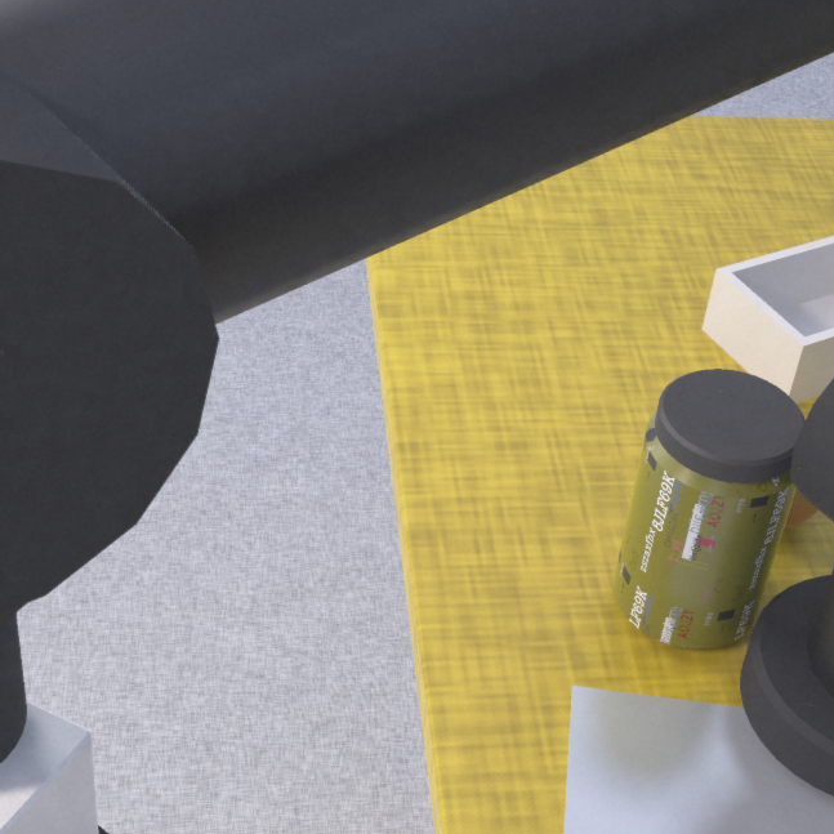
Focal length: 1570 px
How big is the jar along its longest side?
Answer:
14.6 centimeters
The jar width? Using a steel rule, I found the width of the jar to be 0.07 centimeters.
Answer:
It looks closer to 7.6 centimeters, so I'd double-check that 0.07 centimeters.
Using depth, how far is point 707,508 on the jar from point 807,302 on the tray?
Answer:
36.3 centimeters
